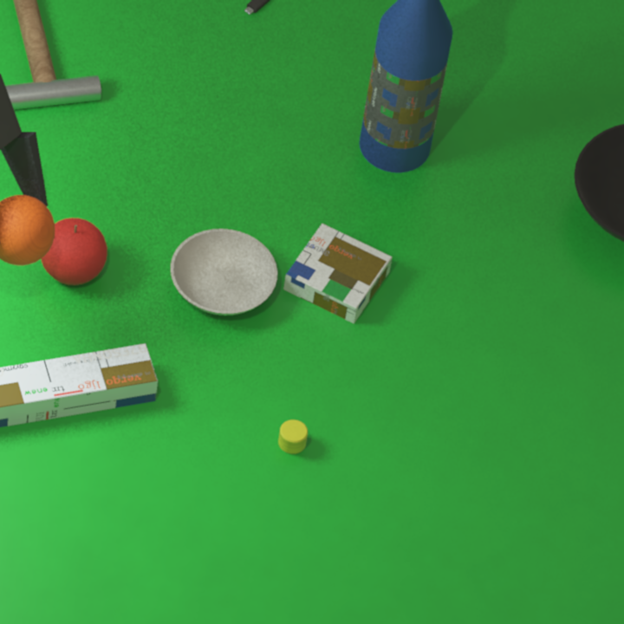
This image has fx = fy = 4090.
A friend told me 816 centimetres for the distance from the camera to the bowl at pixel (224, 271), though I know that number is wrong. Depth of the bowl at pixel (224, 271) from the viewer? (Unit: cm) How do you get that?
True size ≈ 10.9 cm
Edge pixels: (171, 272), (276, 272)
Size in the image = 276 − 171 = 105 px
Distance = focal length × true size ÷ size in the image = 4090 × 10.9 ÷ 105 = 424.6 cm
